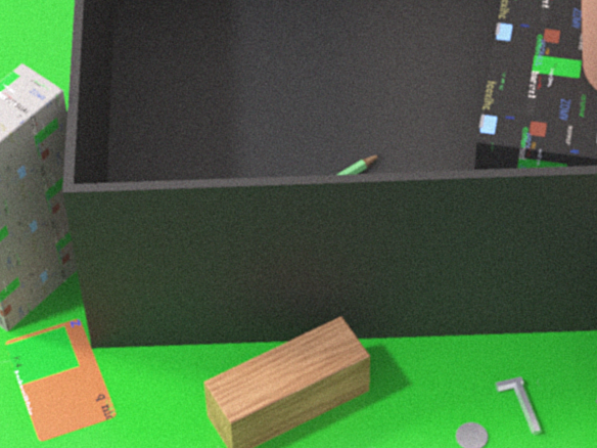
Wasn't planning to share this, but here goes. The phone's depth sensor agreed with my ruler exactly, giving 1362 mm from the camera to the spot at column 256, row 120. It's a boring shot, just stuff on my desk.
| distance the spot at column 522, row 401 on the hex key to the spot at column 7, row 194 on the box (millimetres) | 365 |
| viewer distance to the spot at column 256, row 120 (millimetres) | 1362 |
